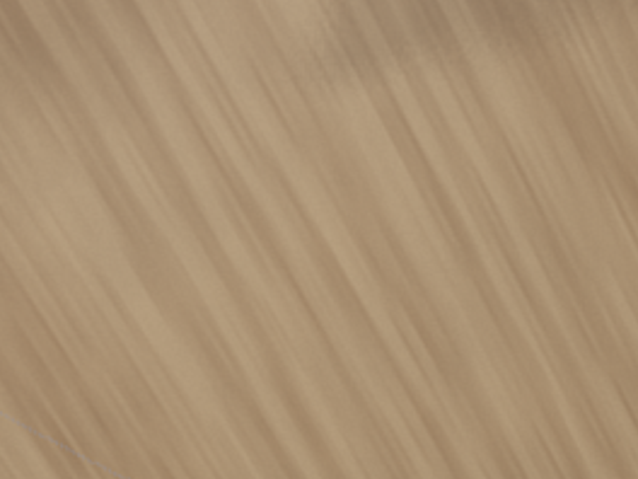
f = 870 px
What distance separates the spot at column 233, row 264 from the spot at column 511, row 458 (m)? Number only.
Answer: 0.078
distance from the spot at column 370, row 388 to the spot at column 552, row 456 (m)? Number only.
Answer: 0.046
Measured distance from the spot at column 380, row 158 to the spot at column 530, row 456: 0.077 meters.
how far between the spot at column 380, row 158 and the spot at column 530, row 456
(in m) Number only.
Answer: 0.077
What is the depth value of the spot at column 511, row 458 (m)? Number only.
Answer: 0.208
